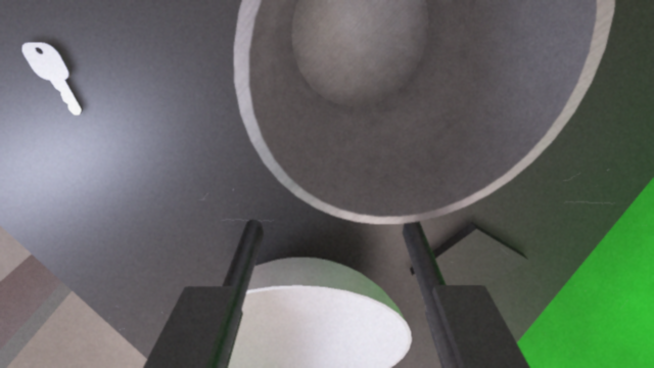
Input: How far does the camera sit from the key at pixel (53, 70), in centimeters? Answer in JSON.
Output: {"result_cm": 15}
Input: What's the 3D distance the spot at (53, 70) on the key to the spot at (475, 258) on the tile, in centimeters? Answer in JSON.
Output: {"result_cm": 34}
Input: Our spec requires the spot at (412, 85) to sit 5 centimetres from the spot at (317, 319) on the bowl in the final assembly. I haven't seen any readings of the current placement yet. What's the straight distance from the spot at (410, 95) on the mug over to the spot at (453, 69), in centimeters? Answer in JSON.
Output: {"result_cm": 3}
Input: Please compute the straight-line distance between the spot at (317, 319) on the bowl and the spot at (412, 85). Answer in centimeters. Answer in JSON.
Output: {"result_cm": 28}
